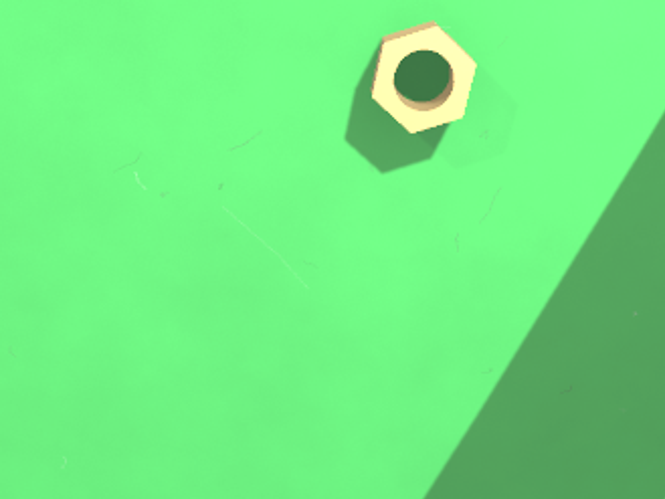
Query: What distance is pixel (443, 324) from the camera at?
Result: roughly 41.6cm
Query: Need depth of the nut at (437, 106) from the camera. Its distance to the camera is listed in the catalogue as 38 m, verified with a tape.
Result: 38 m can't be right. It looks like about 37.5cm.
